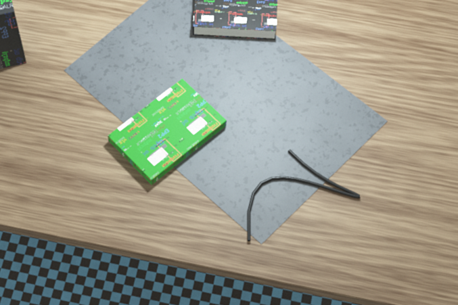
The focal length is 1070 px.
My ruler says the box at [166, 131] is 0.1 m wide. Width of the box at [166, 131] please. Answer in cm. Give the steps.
Actual size ≈ 10.0 cm (as stated)
No estimate is needed, so the answer is 10.0 cm.
